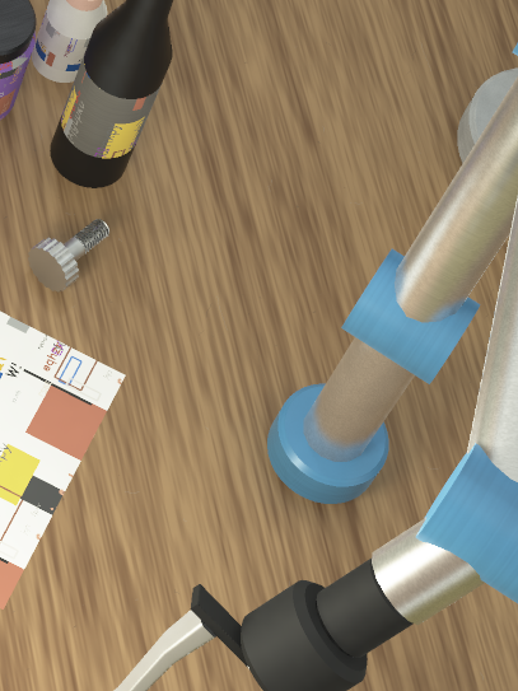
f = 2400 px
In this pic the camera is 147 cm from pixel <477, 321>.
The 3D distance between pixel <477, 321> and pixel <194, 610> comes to 44 cm.
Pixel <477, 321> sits 147 cm from the camera.
